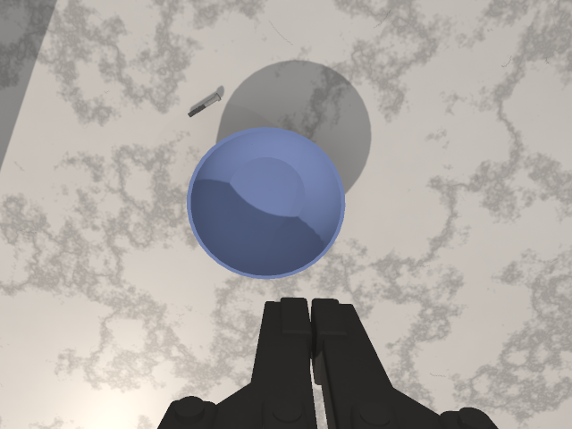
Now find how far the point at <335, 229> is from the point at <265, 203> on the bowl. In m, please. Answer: Measured in 3D, the distance from the point at <265, 203> on the bowl to the point at <335, 229> is 0.064 m.
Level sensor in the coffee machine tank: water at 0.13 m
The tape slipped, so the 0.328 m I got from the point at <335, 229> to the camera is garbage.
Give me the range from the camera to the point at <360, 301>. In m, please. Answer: Relative to the camera, the point at <360, 301> sits at a depth of 0.395 m.
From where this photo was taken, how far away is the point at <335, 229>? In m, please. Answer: The depth of the point at <335, 229> is 0.334 m.
